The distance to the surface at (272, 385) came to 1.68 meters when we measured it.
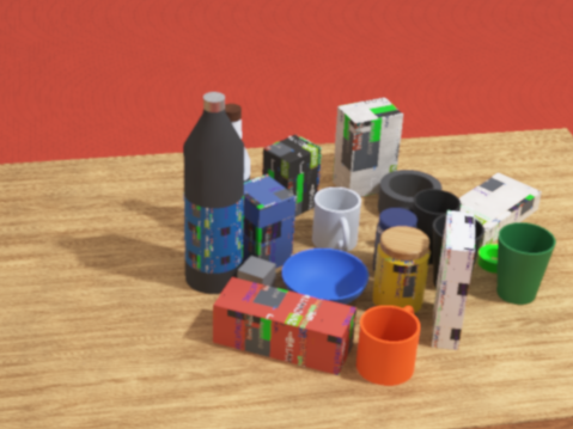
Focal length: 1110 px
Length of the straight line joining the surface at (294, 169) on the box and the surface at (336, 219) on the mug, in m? 0.13 meters
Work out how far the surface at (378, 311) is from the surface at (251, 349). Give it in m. 0.21 meters
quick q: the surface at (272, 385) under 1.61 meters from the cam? Nope
